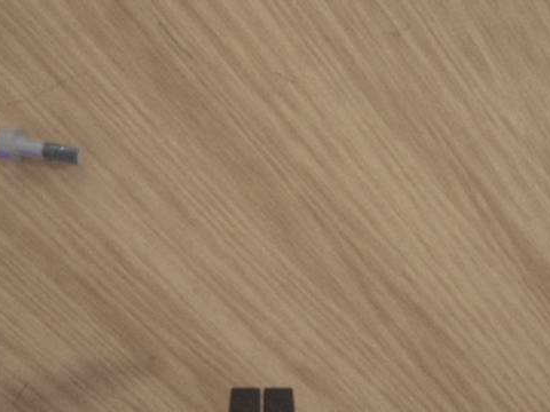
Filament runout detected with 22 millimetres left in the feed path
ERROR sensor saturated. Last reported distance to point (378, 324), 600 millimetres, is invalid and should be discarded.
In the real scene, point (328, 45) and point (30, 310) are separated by 139 millimetres, point to point.
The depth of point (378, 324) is 163 millimetres.
